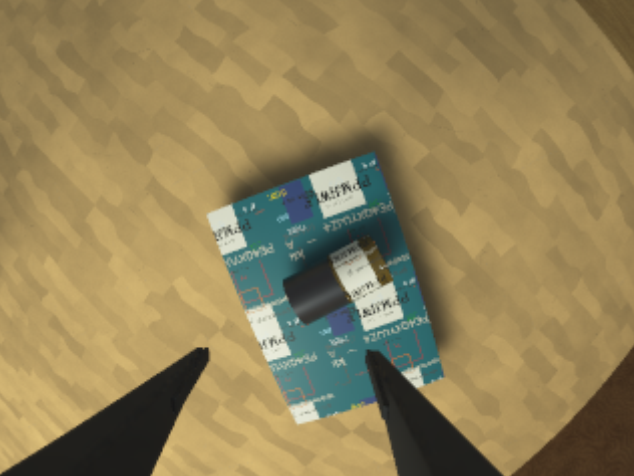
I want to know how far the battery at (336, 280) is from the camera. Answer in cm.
21.3 cm
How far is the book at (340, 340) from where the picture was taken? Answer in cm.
25.2 cm
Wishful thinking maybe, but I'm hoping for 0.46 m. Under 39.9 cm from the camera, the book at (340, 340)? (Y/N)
Y
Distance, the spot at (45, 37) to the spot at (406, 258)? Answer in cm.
38.1 cm
